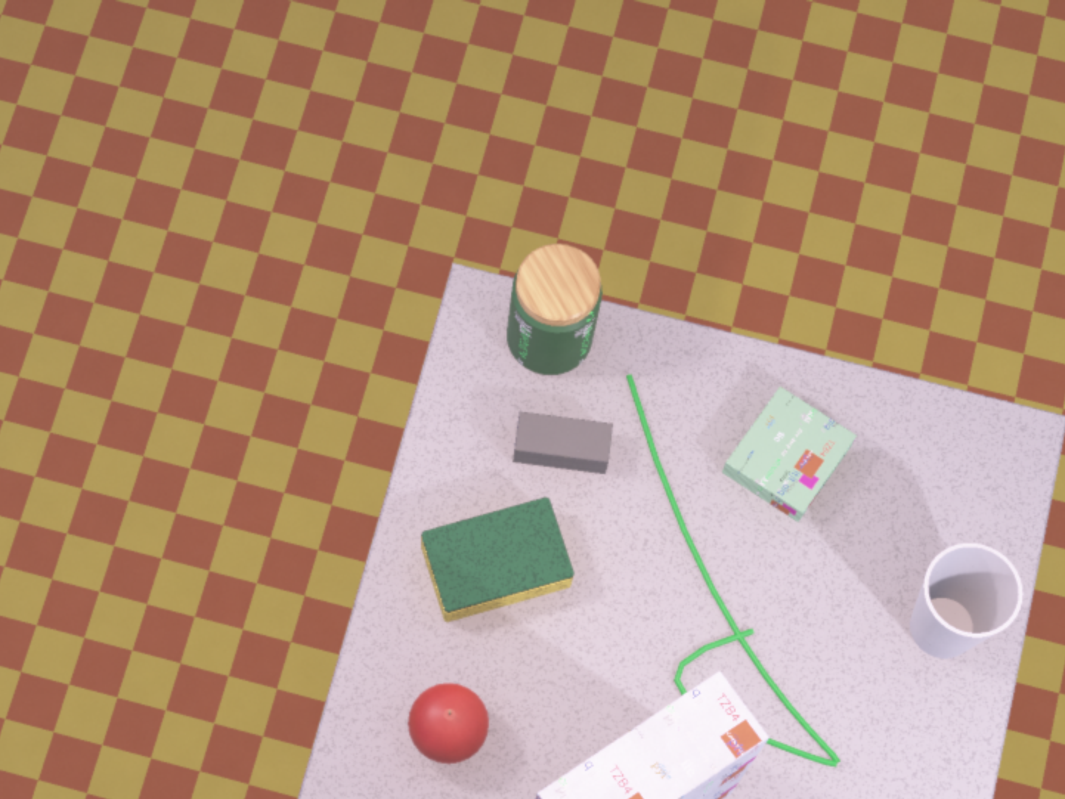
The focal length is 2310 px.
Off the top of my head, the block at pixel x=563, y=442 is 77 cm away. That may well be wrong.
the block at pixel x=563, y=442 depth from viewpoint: 195 cm
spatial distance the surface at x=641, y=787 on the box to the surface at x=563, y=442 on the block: 38 cm
